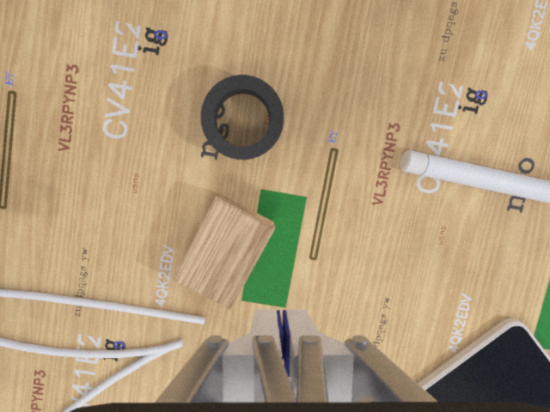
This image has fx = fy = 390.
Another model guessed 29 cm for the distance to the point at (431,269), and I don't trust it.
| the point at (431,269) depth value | 25.6 cm. |
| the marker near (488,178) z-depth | 23.6 cm. |
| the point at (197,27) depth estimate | 22.7 cm. |
